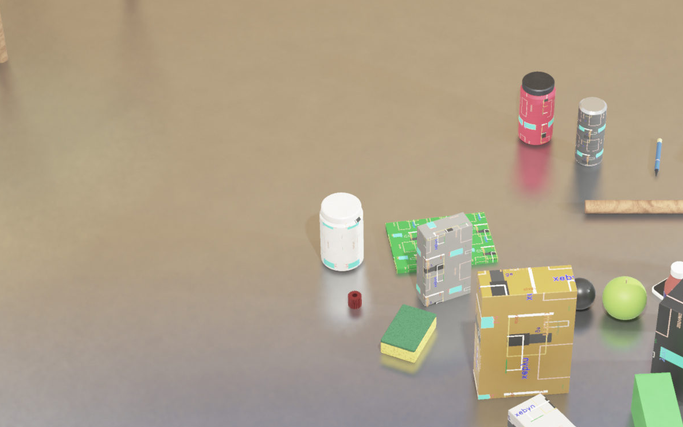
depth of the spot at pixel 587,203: 3.6 m
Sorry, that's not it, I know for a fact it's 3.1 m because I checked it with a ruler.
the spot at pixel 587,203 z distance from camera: 3.1 m
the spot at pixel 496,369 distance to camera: 2.8 m
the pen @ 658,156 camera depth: 3.2 m
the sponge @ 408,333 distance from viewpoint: 2.9 m
